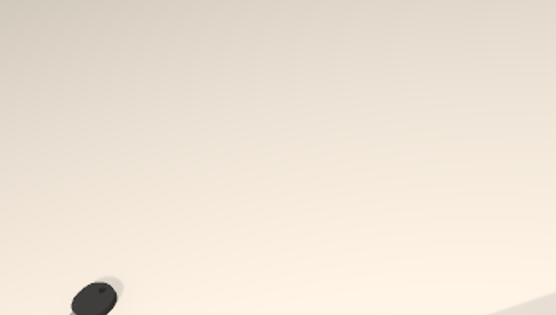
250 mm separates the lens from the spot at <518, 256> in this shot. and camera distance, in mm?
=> 250 mm
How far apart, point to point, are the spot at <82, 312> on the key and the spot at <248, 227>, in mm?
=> roughly 70 mm
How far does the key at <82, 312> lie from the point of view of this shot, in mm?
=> roughly 278 mm
